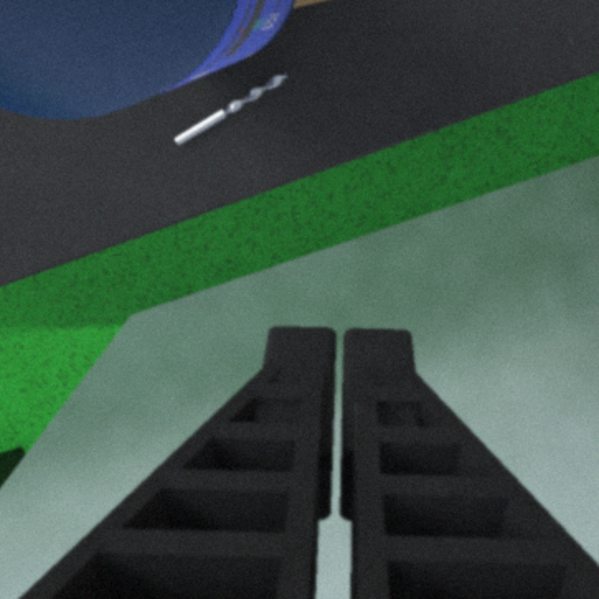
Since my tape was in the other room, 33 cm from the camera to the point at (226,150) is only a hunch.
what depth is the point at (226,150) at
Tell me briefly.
About 29 cm from the camera.

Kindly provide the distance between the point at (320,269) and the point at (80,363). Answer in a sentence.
I get 51.9 cm.

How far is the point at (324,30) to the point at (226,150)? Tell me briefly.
Looks like 6.3 cm.

